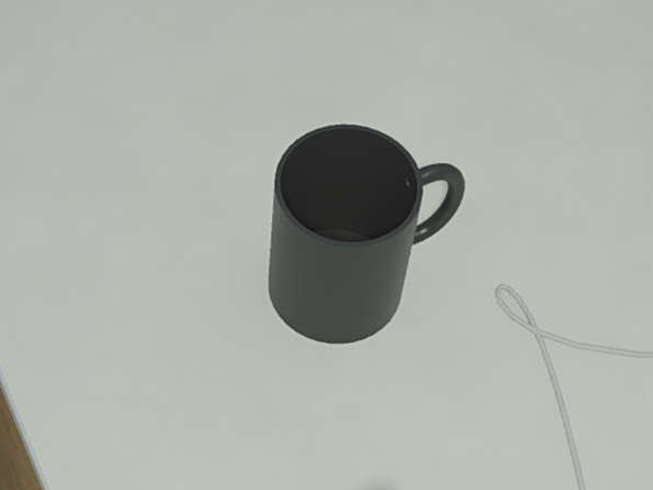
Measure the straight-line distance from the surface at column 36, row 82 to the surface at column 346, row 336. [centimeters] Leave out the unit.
26.5
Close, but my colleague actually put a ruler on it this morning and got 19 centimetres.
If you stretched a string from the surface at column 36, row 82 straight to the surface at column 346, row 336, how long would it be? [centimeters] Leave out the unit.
19
